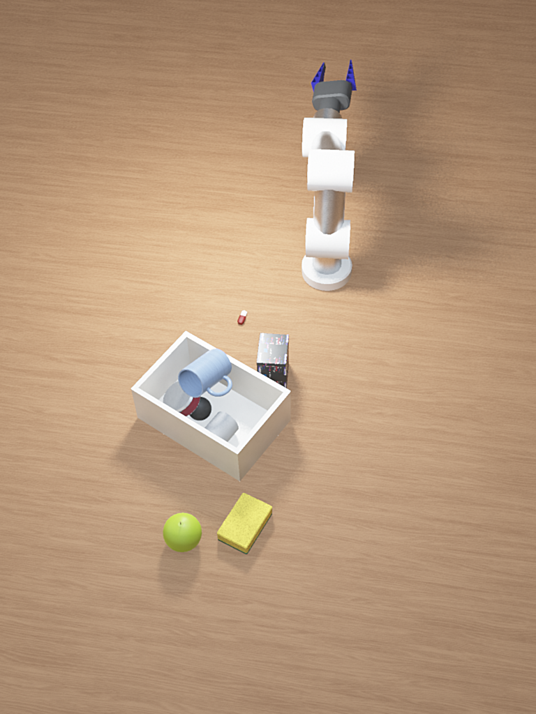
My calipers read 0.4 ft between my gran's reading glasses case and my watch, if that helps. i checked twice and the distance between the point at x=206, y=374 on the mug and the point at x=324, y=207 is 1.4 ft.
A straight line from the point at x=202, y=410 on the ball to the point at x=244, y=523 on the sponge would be 0.8 ft long.
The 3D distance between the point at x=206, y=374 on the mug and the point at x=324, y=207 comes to 1.4 ft.
